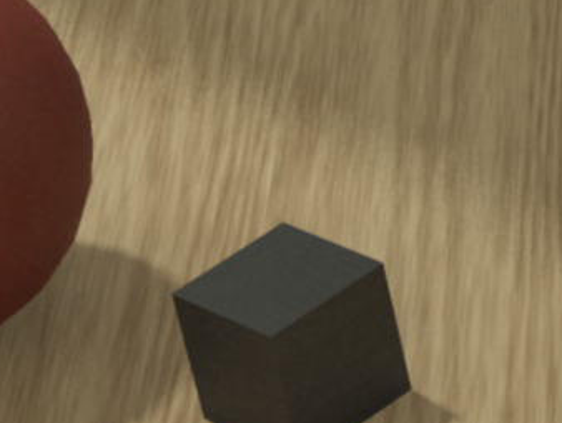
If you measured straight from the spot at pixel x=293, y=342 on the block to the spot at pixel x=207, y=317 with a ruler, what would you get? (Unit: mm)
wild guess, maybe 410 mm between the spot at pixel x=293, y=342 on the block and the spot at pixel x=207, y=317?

16 mm

